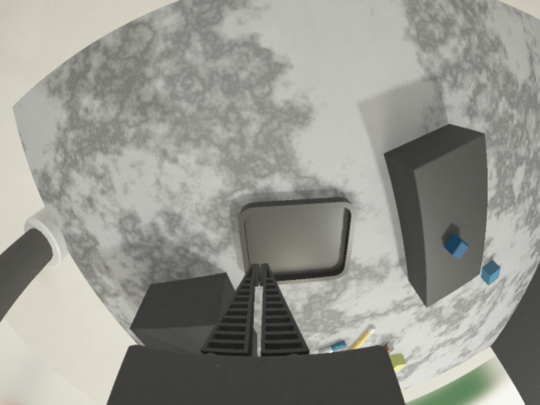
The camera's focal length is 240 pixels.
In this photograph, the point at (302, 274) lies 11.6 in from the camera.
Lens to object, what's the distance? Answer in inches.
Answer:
11.6 in
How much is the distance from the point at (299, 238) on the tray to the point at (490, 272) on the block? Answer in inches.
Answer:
15.4 in
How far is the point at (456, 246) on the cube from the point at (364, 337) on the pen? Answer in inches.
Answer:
9.9 in
